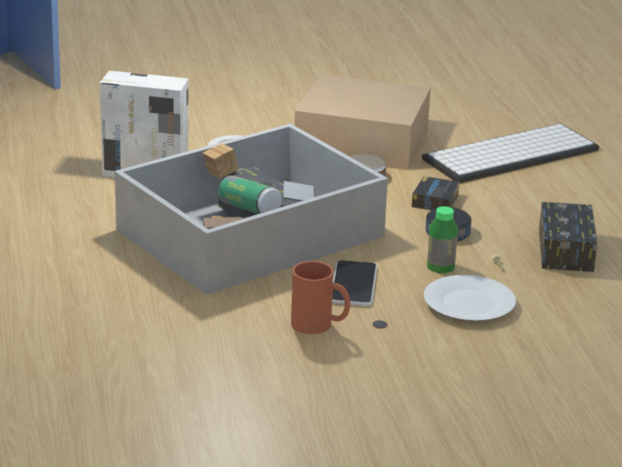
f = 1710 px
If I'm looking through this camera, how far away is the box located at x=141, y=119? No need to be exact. 3.3 metres from the camera.
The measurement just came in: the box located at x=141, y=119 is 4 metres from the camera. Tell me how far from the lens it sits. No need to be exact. That's 4 metres.
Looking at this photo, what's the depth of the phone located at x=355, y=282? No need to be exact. It's 3.6 metres away.
